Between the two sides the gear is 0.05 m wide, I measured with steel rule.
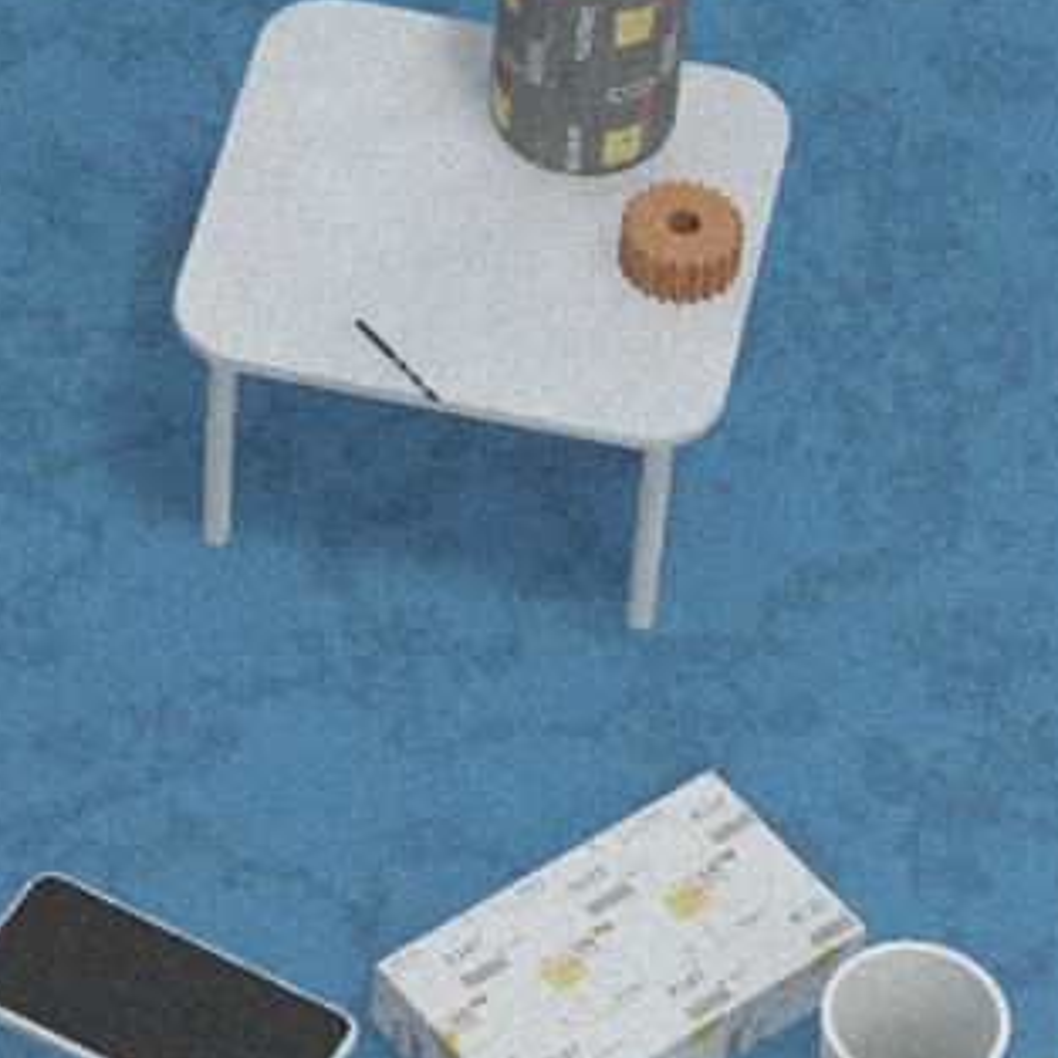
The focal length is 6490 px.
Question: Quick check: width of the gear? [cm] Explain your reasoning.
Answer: Physical size = 5.0 cm (from the question)
No estimate is needed, so the answer is 5.0 cm.
